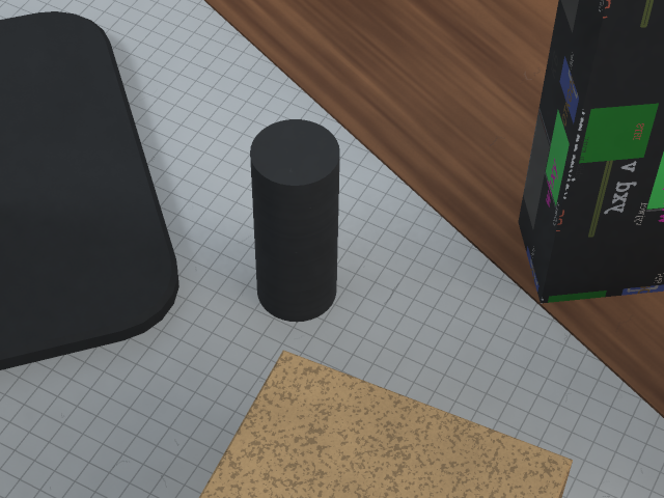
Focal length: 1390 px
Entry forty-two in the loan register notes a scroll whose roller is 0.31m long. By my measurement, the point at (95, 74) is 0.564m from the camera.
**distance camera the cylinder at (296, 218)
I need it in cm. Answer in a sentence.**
The cylinder at (296, 218) sits 45.6 cm from the camera.

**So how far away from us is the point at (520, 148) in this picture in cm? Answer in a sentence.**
Seen from the camera, the point at (520, 148) lies at a depth of 55.3 cm.

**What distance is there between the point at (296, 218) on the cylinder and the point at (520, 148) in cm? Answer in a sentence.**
Taking depth into account, the point at (296, 218) on the cylinder and the point at (520, 148) are 13.4 cm apart.

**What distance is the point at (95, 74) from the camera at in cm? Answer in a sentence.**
Along the camera's viewing axis, the point at (95, 74) is 56.4 cm out.

